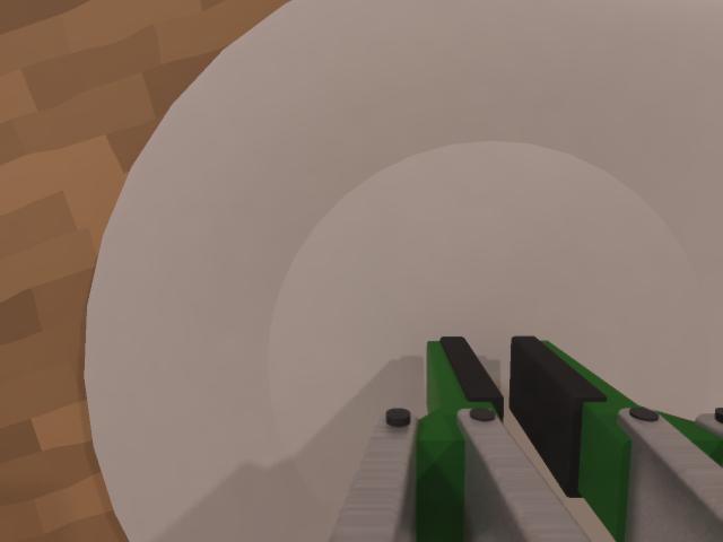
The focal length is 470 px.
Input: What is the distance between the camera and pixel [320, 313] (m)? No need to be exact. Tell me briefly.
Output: Estimated at 0.16 m.
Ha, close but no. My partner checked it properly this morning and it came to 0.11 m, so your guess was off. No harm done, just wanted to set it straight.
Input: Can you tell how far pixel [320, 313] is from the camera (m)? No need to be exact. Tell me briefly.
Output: Depth: 0.11 m.
